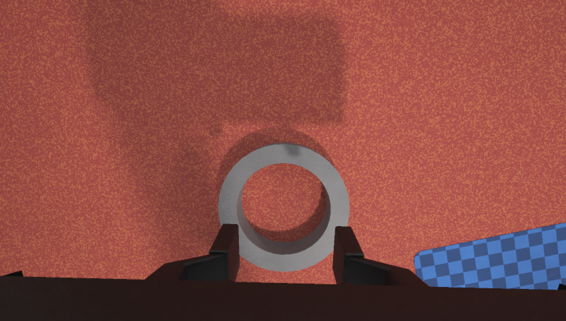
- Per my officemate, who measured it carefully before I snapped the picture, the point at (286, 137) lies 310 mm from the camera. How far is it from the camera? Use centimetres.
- 31 cm
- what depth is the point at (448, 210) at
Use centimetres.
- 31.6 cm
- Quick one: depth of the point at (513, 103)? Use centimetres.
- 29.9 cm
